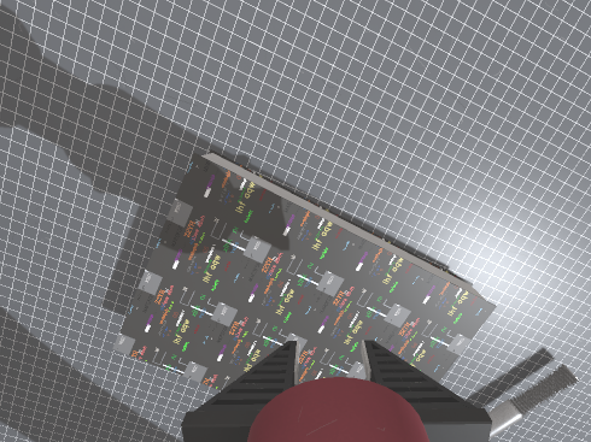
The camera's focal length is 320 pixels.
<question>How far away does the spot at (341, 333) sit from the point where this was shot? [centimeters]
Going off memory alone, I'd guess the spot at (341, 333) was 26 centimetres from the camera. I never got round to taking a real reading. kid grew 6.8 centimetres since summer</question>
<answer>21.6 cm</answer>
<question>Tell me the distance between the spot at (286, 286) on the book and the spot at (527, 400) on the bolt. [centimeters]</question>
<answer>22.1 cm</answer>
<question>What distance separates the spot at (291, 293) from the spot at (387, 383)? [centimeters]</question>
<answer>10.2 cm</answer>
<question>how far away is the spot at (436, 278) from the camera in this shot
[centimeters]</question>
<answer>20.3 cm</answer>
